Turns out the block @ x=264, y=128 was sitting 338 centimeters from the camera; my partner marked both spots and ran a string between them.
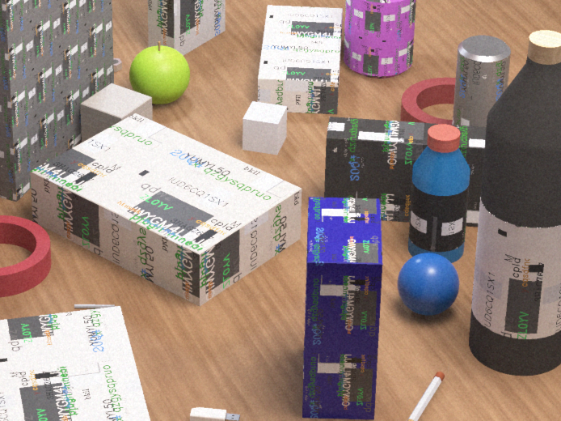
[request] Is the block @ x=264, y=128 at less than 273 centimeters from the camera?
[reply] No
